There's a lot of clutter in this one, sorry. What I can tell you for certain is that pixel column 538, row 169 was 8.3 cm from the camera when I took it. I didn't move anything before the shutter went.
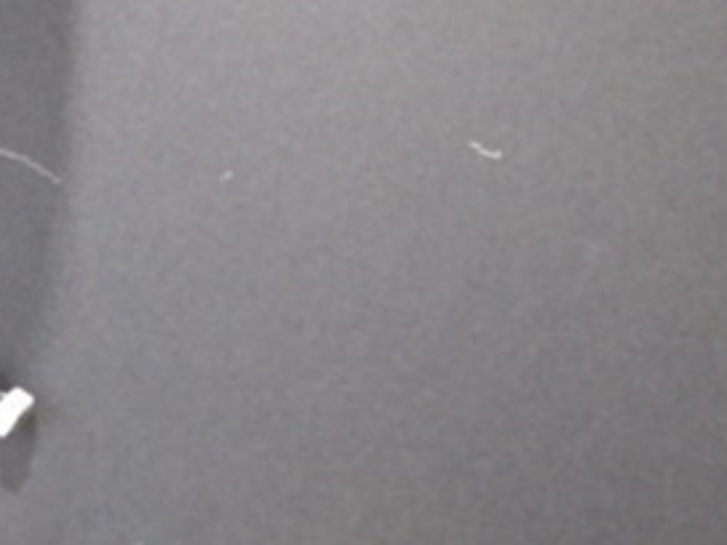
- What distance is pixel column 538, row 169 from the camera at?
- The z-distance from the camera to pixel column 538, row 169 is 8.3 cm.
